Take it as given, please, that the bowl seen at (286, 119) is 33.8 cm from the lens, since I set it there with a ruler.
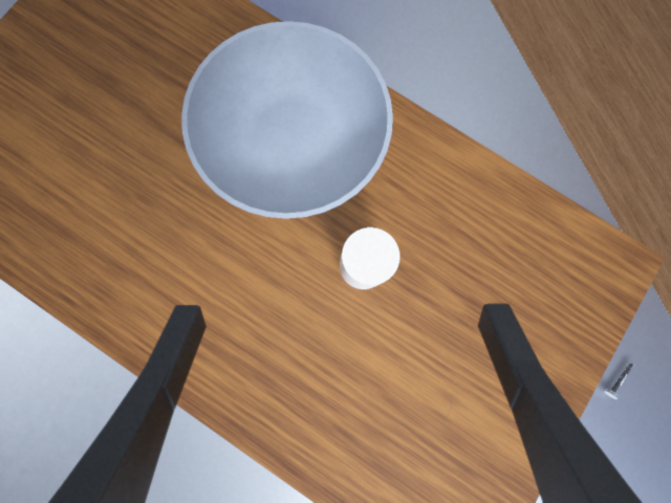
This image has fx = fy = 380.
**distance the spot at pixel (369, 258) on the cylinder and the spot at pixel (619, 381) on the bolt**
23.6 cm

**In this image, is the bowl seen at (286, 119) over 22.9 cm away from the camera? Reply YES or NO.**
YES

